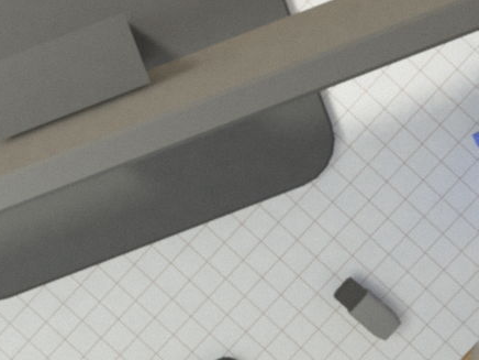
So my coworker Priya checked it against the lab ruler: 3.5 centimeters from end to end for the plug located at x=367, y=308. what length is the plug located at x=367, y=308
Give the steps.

Actual size ≈ 3.5 cm (from the question)
There's nothing to calculate: the length is 3.5 cm.
